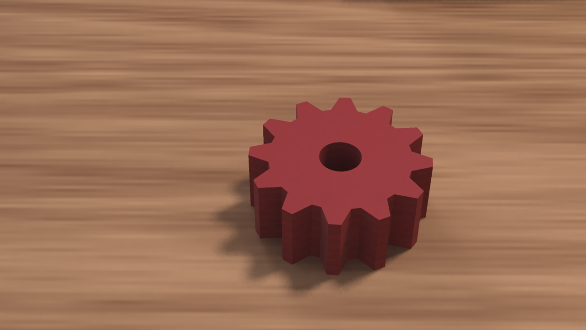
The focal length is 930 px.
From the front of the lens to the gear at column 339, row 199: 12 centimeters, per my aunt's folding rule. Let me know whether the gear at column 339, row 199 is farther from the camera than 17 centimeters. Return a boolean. false
